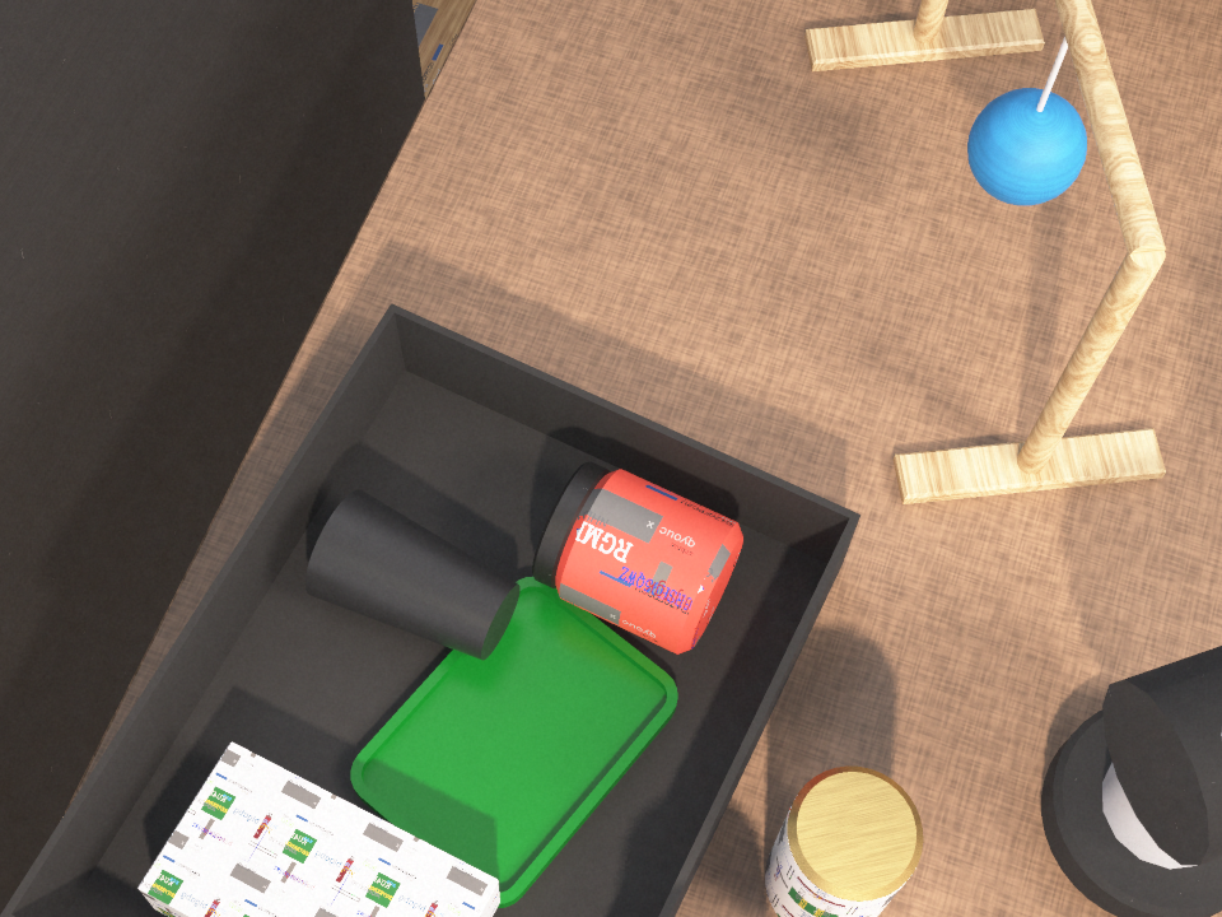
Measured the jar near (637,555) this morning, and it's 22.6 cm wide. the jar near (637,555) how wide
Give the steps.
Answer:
Physical size: about 22.6 cm (given)
Answer: 22.6 cm
